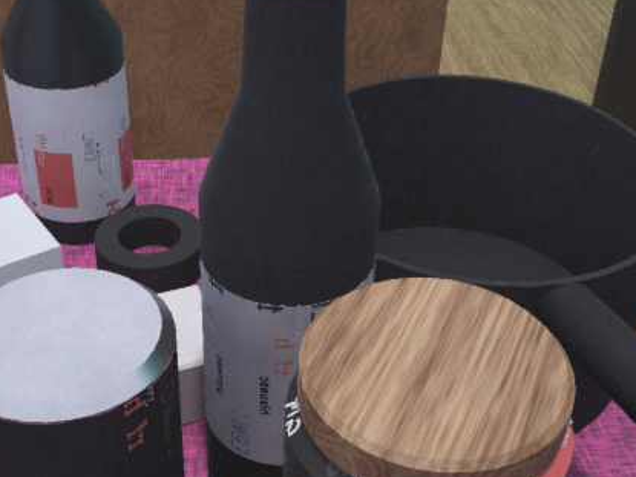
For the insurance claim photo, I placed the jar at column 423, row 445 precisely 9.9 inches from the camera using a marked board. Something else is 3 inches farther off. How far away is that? 12.9 inches
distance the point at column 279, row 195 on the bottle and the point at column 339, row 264 roughly 1.4 inches
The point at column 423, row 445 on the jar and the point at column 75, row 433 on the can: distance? roughly 4.3 inches
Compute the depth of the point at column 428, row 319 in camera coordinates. roughly 11.5 inches
